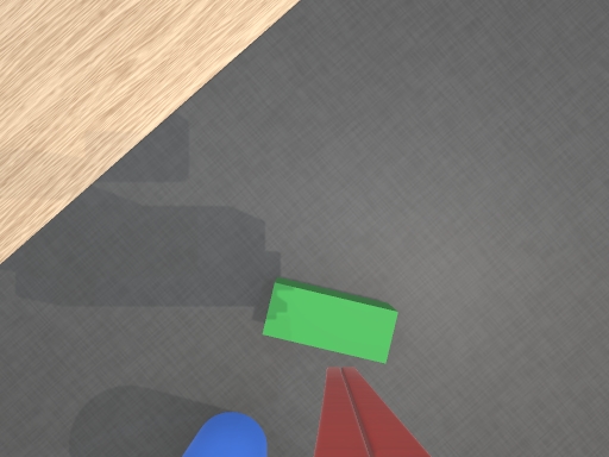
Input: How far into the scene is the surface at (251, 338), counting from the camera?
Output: 19.3 cm
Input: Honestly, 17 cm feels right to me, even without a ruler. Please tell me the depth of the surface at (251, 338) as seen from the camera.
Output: 19.3 cm
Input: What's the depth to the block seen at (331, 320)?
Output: 17.4 cm
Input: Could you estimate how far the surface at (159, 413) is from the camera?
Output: 19.3 cm
